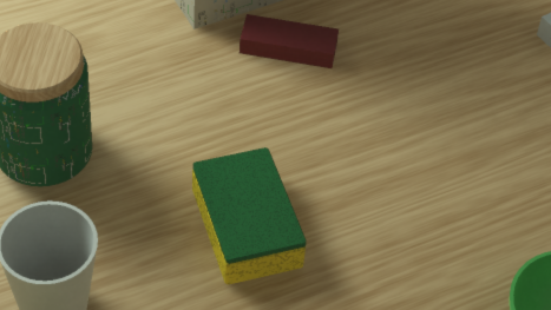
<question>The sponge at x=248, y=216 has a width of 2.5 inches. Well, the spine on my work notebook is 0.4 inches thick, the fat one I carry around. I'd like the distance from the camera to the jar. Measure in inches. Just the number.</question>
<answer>37.9</answer>
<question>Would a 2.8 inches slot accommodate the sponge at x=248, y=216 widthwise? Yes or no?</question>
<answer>yes</answer>
